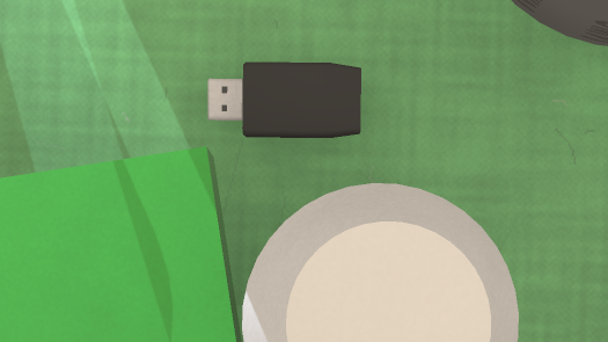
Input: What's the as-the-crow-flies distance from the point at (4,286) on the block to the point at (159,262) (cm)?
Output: A straight line from the point at (4,286) on the block to the point at (159,262) would be 2.9 cm long.
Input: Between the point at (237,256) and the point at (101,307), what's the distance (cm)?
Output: In the real scene, the point at (237,256) and the point at (101,307) are separated by 3.9 cm, point to point.
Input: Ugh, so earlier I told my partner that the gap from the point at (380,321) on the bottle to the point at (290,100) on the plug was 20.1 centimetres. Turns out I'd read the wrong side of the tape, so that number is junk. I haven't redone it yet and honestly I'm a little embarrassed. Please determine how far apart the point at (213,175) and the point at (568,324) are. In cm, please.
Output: The Euclidean distance from the point at (213,175) to the point at (568,324) measures 7.7 cm.
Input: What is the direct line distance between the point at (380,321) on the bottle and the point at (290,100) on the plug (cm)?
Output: A straight line from the point at (380,321) on the bottle to the point at (290,100) on the plug would be 11.3 cm long.
